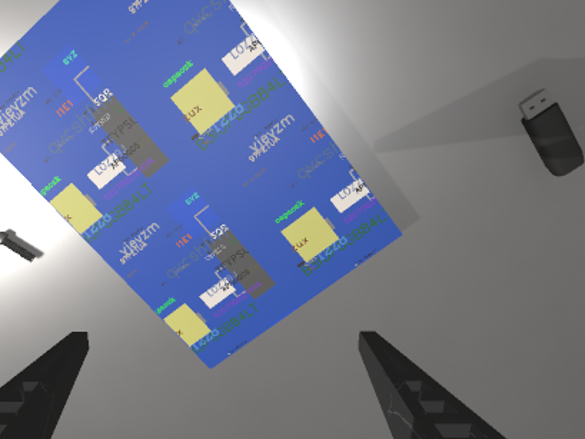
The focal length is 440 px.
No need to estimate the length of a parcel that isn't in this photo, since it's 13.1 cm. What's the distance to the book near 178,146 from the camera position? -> 20.9 cm.
